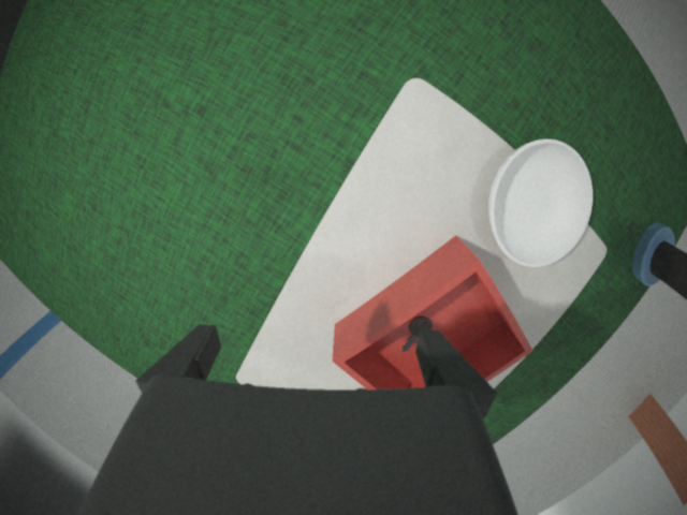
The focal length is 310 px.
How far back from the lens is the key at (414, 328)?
31.9 centimetres
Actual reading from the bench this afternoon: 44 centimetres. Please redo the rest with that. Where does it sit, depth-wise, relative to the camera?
44 centimetres
